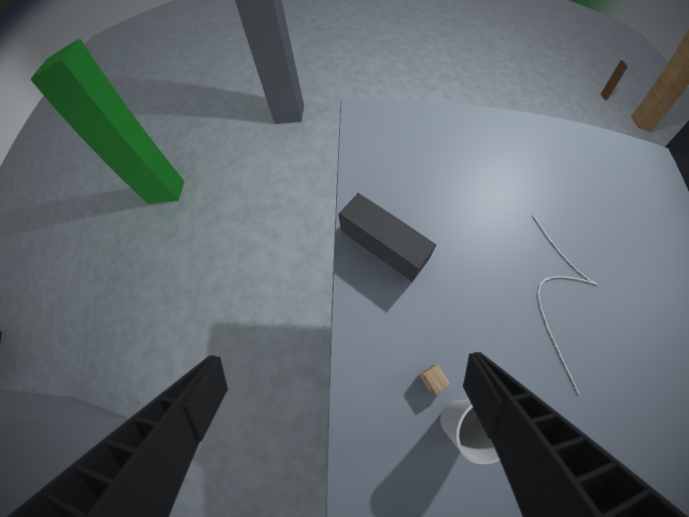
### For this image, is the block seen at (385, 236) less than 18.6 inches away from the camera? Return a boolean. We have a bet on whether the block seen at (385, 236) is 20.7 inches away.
true

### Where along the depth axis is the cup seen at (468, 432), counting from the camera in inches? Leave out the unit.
13.1

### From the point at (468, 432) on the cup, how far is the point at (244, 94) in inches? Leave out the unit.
82.4

